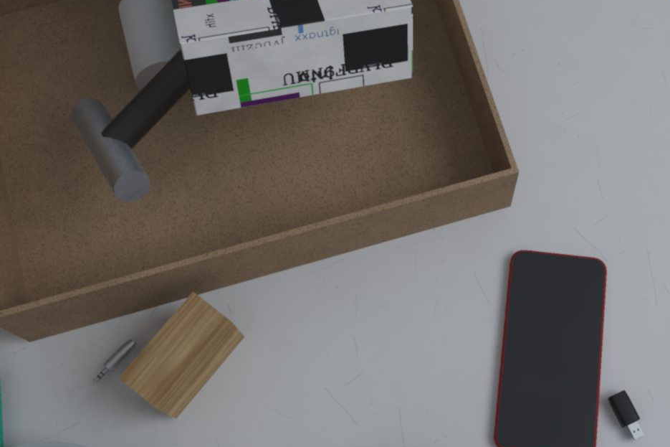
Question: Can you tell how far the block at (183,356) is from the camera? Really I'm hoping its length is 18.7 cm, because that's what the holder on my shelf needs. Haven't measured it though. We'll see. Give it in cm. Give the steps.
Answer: Real size ~ 8.1 cm
Edge pixels: (146, 399), (219, 312)
Size in pixels = sqrt((219 - 146)**2 + (399 - 312)**2) = 114 px
Focal length ~ 940 px
Distance = focal length * real size / size in pixels = 940 * 8.1 / 114 = 66.8 cm
